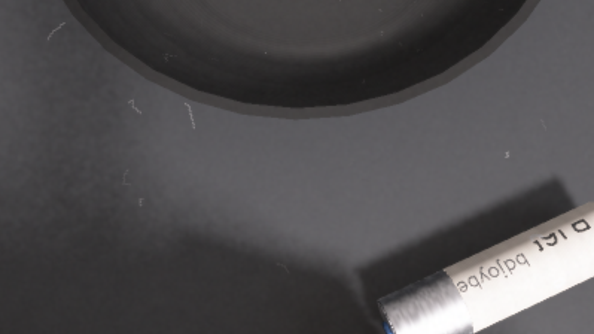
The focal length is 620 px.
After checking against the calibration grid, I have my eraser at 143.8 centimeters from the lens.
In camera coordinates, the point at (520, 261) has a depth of 15.6 centimeters.
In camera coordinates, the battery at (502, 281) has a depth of 15.5 centimeters.
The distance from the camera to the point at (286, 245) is 17.9 centimeters.
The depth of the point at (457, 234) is 17.6 centimeters.
